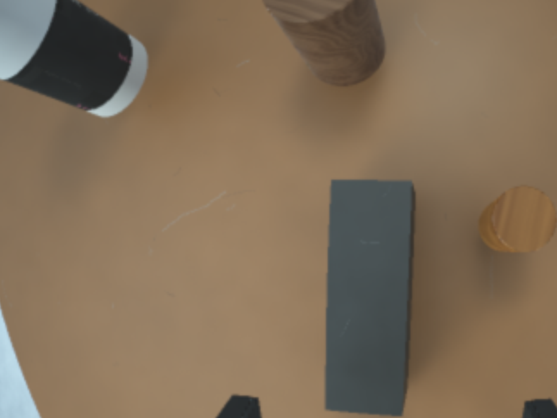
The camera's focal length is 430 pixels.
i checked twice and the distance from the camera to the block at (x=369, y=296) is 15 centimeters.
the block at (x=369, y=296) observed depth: 15 centimeters.
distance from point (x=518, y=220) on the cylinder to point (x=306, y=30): 9.8 centimeters.
